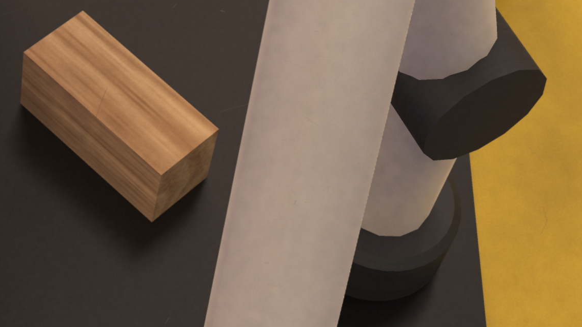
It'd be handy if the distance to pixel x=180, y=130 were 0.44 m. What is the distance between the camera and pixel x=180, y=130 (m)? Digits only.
0.67
